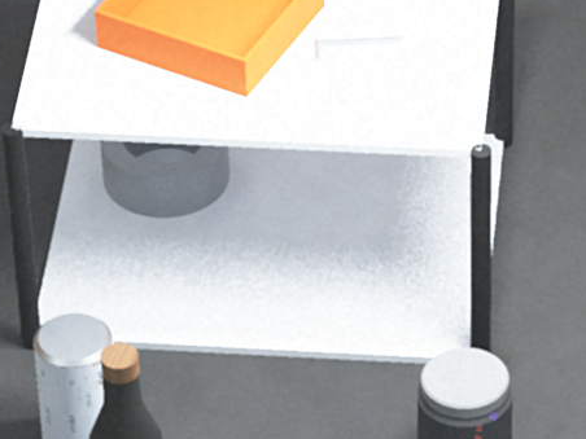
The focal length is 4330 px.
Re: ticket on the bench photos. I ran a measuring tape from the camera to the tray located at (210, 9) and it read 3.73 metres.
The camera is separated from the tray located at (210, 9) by 3.73 metres.
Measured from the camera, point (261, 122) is 3.62 metres away.
